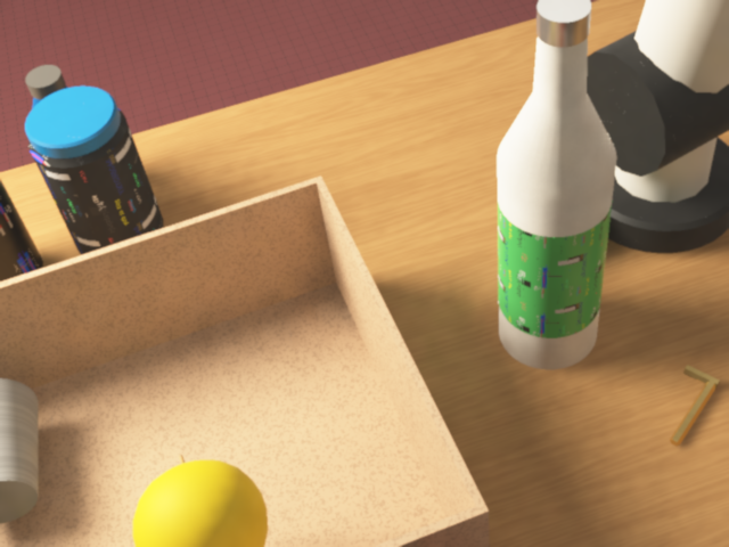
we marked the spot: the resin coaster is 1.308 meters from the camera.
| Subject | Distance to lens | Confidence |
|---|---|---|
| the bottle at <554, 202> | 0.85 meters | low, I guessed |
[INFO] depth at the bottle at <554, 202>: 0.636 meters
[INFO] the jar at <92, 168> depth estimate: 0.802 meters
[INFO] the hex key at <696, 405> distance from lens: 0.733 meters
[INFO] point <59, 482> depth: 0.752 meters
